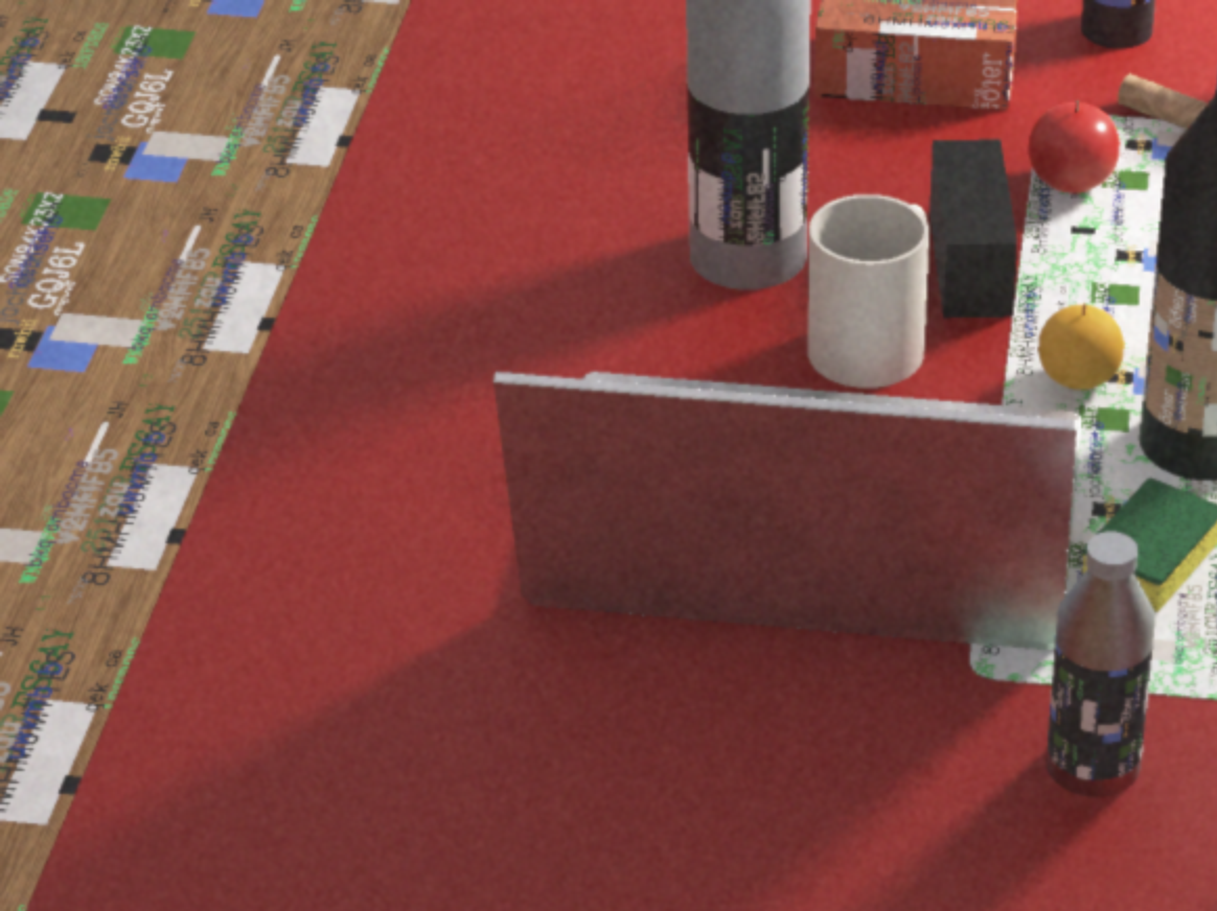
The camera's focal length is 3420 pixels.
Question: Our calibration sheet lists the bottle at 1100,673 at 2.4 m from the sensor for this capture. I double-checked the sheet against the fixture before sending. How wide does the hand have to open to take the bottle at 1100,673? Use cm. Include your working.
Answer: Distance = 240.0 cm (your figure)
Edges: (1055, 660), (1148, 669)
Apparent size = √((1148 − 1055)² + (669 − 660)²) = 93 px
Physical size = distance × apparent size ÷ focal length = 240.0 × 93 ÷ 3420 = 6.5 cm
